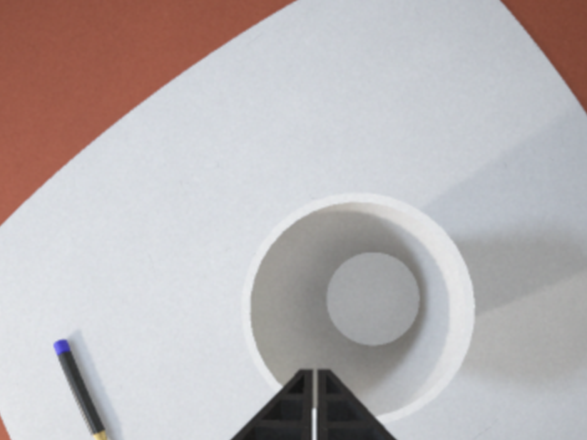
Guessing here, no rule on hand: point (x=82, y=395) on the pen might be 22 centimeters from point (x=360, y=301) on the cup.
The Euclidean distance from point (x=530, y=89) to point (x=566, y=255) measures 9 centimeters.
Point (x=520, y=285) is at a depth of 21 centimeters.
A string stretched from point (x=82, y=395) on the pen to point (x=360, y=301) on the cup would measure 19 centimeters.
